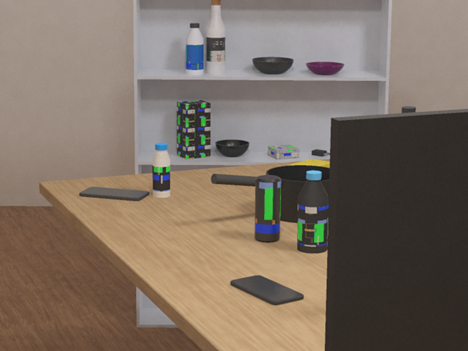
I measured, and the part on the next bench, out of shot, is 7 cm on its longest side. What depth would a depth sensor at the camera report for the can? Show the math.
True size ≈ 14.0 cm
Opposite edges: (267, 242), (268, 175)
Apparent size = √((268 - 267)² + (242 - 175)²) = 67 px
Focal length ≈ 1190 px
Depth = focal length × true size / apparent size = 1190 × 14.0 / 67 = 248.7 cm
